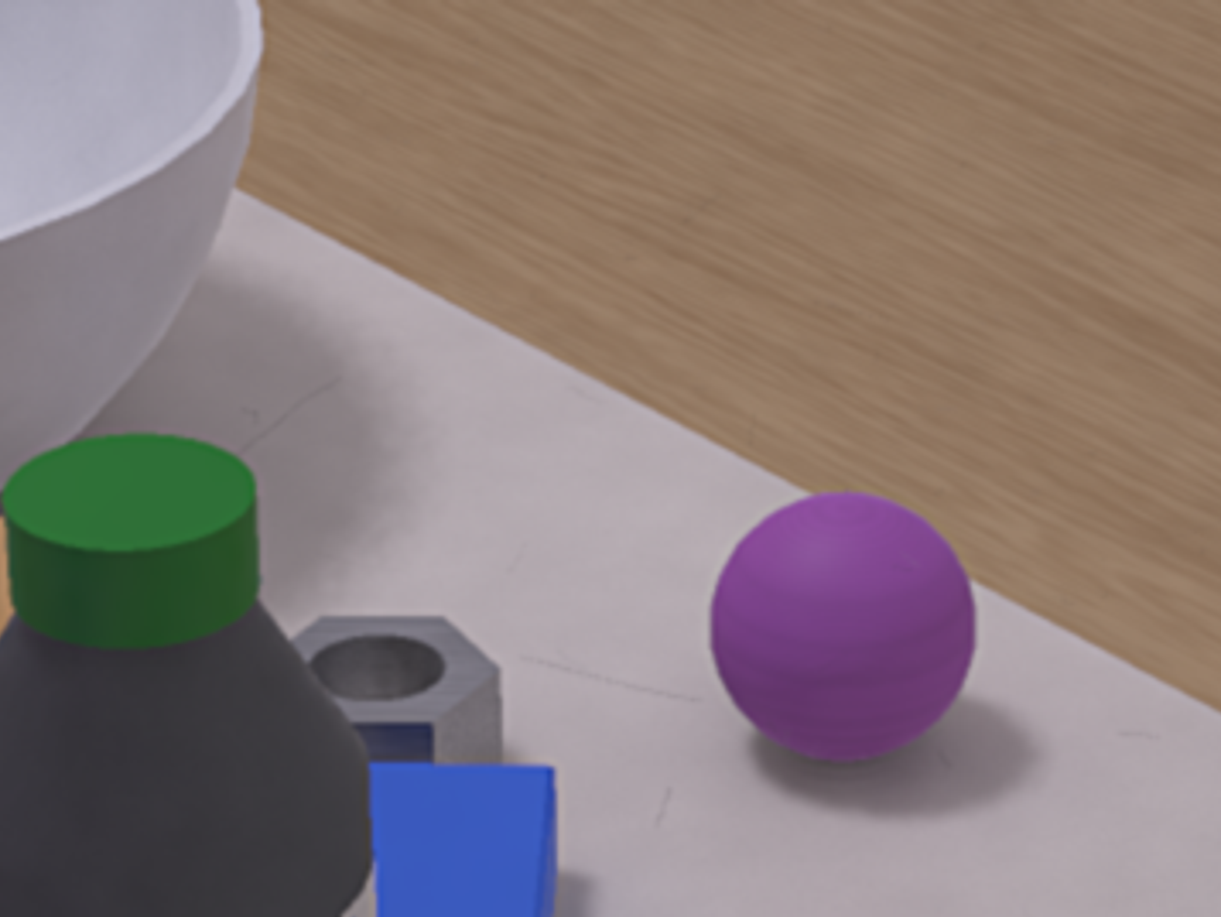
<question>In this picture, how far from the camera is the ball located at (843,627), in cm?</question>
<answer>88.9 cm.</answer>
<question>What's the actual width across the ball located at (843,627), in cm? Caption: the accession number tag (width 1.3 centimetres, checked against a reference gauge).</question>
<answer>3.9 cm.</answer>
